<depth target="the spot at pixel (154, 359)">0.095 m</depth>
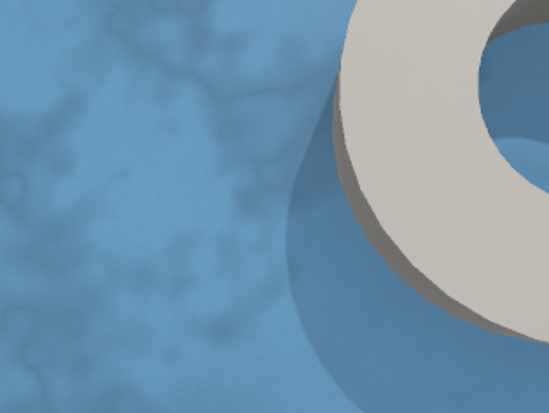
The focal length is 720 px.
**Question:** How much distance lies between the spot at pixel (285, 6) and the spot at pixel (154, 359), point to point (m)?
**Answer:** 0.052 m

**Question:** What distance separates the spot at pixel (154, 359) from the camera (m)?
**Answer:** 0.095 m

